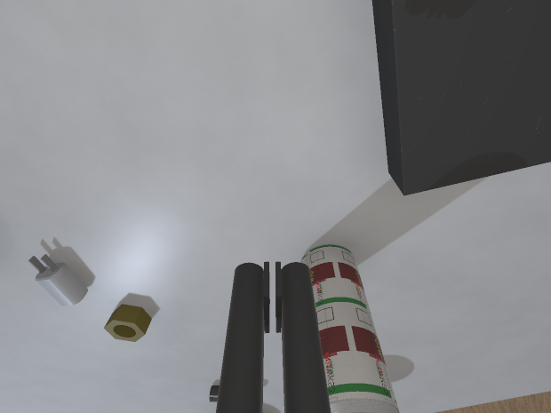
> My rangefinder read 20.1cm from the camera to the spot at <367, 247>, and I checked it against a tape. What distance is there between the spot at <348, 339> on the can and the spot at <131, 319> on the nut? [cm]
18.8 cm
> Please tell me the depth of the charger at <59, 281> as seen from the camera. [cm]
20.8 cm
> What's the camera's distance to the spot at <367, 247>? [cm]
20.1 cm
